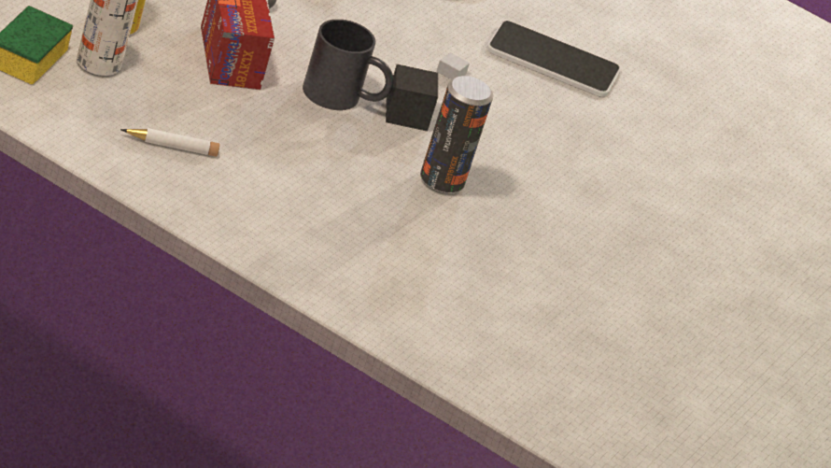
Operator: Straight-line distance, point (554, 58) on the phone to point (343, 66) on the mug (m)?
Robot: 0.34 meters.
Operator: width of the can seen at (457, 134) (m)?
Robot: 0.05 meters.
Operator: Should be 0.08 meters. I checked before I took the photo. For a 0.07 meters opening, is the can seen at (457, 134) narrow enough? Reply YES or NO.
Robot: NO.
